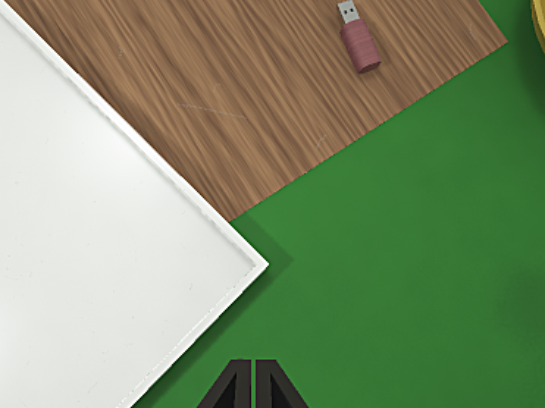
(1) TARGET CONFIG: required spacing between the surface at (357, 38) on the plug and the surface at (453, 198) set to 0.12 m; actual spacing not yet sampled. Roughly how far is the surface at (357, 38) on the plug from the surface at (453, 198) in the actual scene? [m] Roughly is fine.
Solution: 0.09 m.
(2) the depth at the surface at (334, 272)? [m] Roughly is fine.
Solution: 0.28 m.
